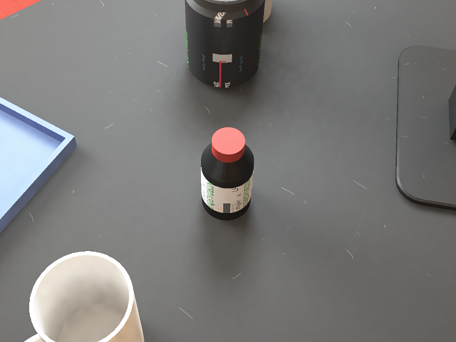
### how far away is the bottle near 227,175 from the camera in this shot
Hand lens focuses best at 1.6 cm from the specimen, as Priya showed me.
59.8 cm

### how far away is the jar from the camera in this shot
67.1 cm

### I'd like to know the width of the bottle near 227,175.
4.8 cm

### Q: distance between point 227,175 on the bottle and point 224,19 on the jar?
16.9 cm

